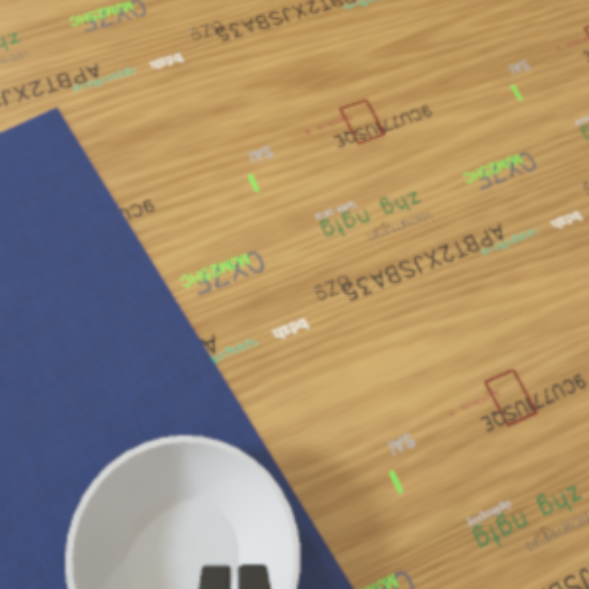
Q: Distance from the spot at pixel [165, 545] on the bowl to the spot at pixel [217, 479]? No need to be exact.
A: 0.04 metres
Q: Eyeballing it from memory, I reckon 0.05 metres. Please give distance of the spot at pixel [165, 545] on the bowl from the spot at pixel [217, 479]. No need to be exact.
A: 0.04 metres
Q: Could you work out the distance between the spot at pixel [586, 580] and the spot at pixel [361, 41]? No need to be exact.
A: 0.36 metres
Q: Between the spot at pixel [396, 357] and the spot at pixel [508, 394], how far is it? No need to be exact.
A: 0.07 metres
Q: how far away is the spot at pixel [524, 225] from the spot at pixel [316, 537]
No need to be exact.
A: 0.23 metres
